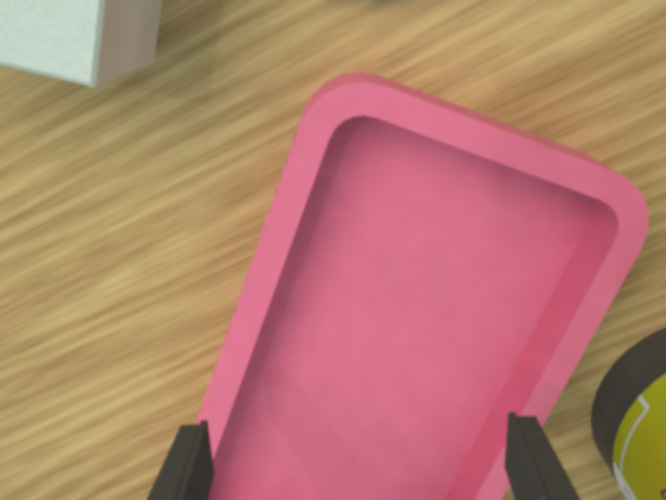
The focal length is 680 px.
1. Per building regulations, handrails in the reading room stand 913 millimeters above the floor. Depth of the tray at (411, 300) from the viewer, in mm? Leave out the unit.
161
